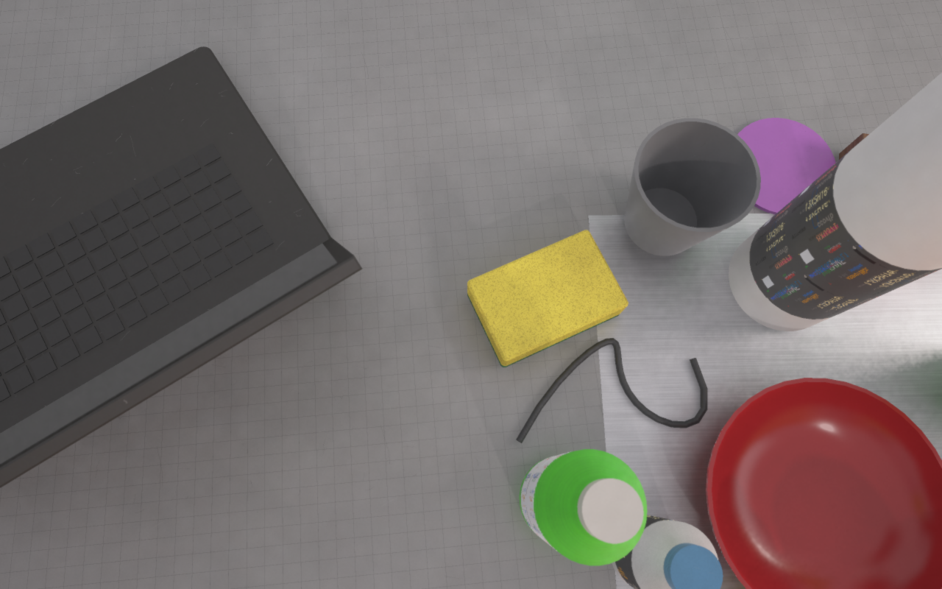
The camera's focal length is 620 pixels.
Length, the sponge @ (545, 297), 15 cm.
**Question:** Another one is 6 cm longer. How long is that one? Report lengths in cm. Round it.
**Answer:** 21 cm

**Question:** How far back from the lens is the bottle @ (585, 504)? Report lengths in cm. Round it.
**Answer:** roughly 41 cm

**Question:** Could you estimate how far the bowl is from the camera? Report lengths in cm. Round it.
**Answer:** roughly 63 cm

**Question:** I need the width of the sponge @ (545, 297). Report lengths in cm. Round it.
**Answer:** roughly 10 cm

